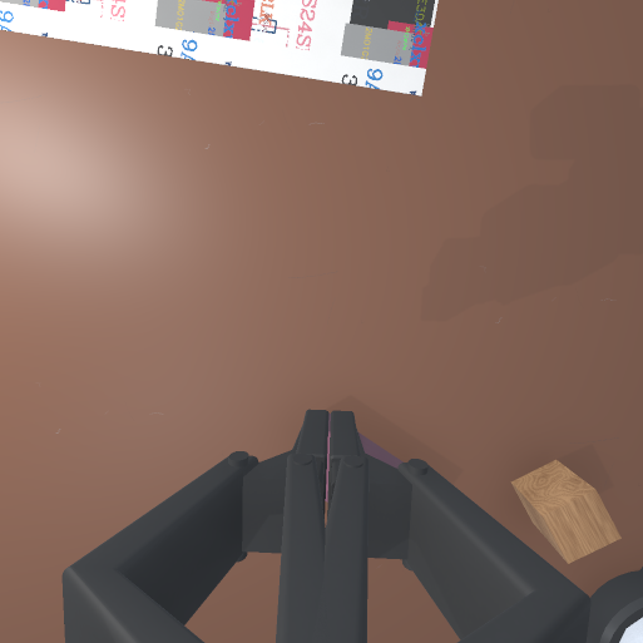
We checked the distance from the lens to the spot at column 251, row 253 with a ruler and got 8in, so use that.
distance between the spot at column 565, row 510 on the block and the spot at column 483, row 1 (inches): 11
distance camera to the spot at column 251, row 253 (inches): 8
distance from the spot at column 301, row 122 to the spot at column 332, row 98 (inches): 1
